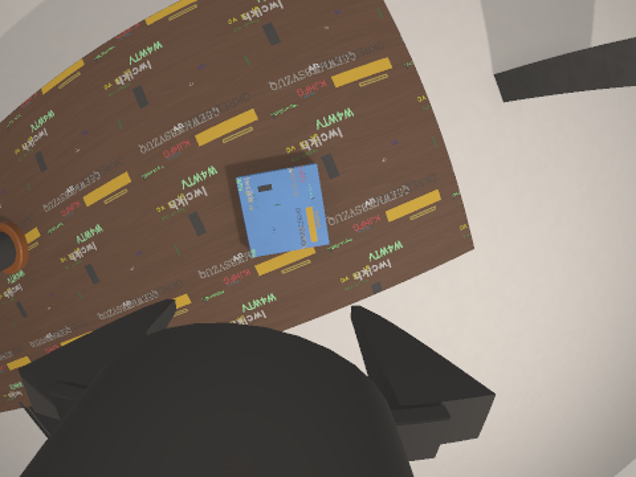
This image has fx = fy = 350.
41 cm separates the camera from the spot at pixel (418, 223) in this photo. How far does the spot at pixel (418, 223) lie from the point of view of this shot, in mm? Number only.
410
